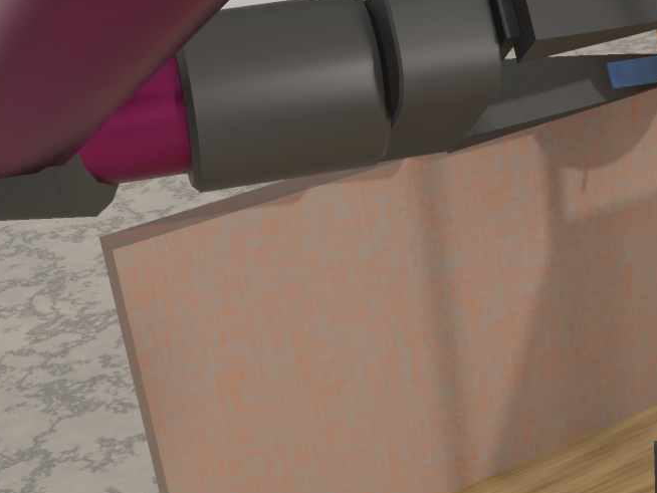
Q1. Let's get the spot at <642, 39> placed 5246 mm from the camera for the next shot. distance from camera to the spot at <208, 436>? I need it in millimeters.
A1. ~518 mm

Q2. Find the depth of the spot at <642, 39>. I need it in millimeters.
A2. ~4572 mm

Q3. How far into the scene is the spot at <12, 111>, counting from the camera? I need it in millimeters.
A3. ~339 mm

